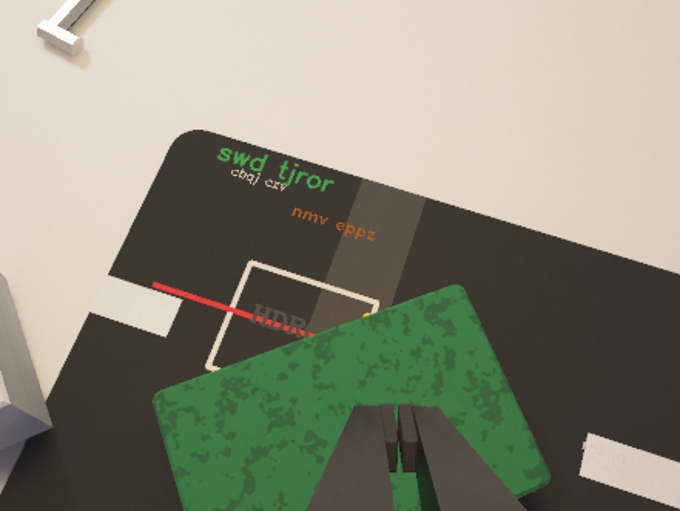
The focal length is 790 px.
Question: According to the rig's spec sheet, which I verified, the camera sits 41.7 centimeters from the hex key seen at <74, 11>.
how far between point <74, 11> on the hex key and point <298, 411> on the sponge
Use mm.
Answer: 253 mm

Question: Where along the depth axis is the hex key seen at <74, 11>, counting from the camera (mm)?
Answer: 417 mm

